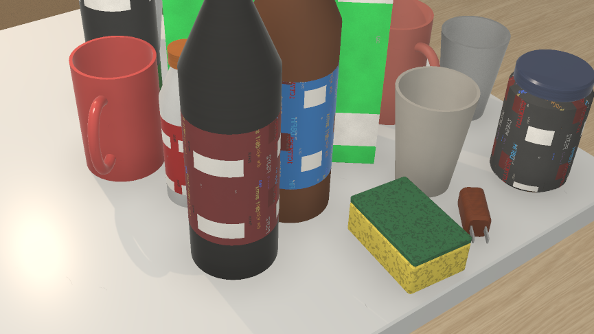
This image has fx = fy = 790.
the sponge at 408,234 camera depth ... 65 cm.
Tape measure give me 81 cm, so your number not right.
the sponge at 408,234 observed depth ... 81 cm.
